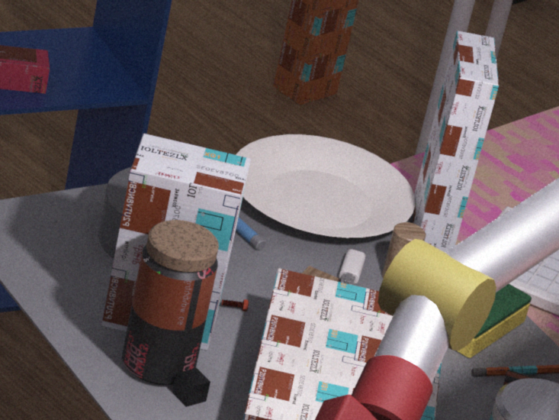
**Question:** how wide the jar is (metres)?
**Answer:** 0.06 meters

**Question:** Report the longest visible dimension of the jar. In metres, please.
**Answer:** 0.14 meters

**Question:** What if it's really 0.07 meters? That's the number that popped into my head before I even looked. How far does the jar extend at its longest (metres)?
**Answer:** 0.14 meters

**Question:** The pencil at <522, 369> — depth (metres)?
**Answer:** 2.25 meters

